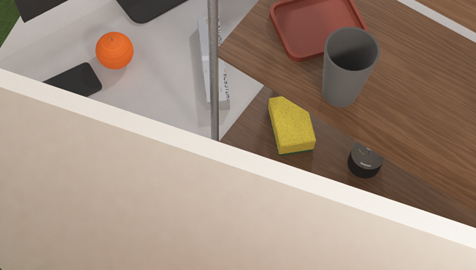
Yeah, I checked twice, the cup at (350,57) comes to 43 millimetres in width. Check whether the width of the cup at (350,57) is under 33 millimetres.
No.
